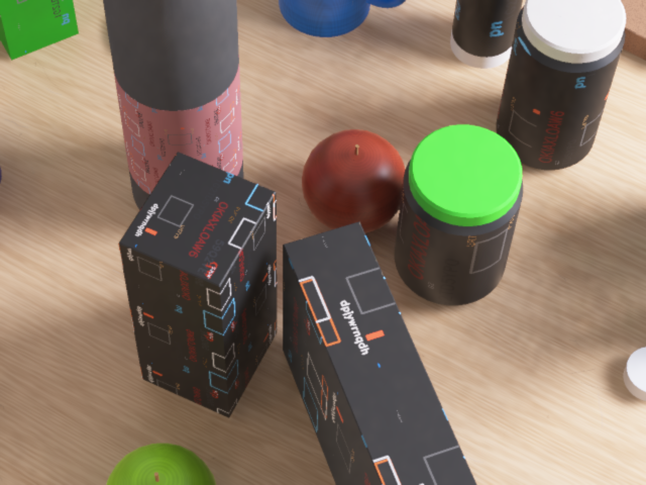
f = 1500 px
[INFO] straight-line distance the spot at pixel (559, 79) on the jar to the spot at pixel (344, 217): 18.7 cm
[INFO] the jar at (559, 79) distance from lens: 108.9 cm
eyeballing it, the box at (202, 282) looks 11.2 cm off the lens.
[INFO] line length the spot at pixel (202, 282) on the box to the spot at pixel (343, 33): 40.7 cm
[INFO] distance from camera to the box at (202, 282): 91.8 cm
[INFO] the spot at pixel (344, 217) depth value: 111.1 cm
